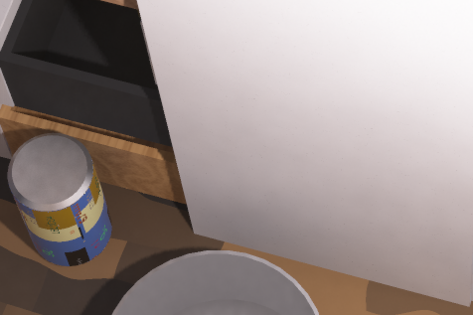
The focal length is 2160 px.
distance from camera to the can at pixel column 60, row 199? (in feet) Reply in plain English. Looks like 5.4 feet.
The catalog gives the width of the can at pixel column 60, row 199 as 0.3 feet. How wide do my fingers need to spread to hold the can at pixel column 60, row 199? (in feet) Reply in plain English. The stated value is 0.3 feet.
